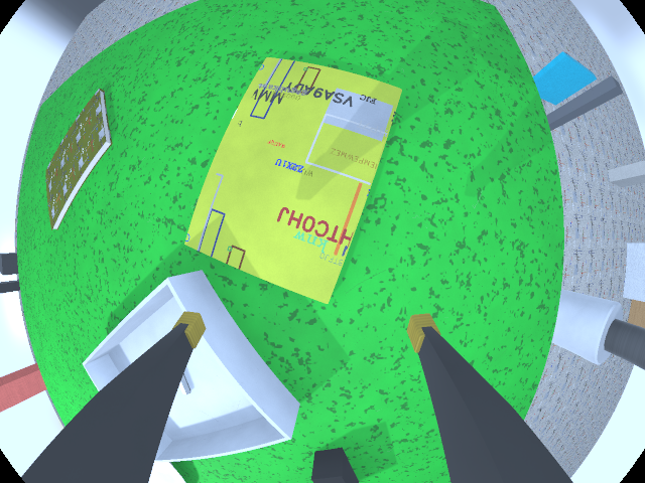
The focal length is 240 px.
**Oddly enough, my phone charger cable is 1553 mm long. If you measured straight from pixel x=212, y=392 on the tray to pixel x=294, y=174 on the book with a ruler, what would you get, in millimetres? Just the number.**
203

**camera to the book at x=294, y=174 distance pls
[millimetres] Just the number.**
157

